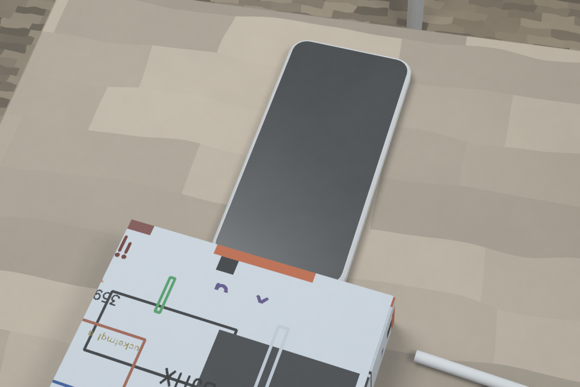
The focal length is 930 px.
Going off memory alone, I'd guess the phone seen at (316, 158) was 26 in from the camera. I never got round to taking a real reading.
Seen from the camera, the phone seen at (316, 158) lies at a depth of 19.6 in.
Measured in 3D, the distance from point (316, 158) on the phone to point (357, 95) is 1.8 in.
